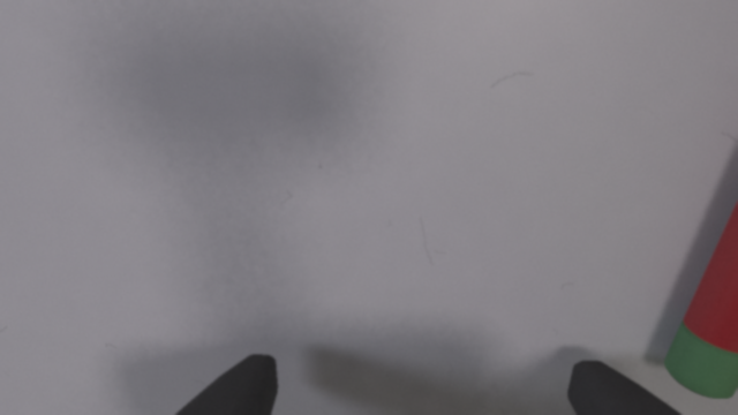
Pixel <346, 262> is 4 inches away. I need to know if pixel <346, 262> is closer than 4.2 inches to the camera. Yes
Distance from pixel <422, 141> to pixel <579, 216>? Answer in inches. 1.4 inches
